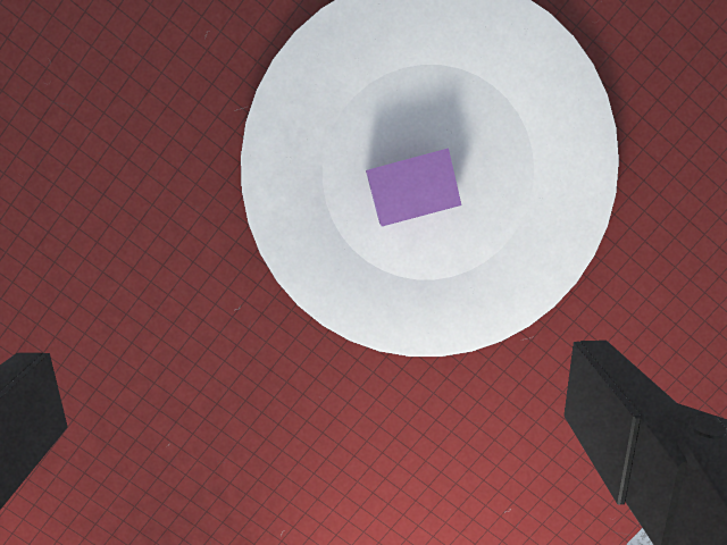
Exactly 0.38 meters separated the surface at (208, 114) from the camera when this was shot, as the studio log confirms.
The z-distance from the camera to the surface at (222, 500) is 0.43 meters.
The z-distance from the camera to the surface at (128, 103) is 0.38 meters.
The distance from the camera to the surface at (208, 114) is 0.38 meters.
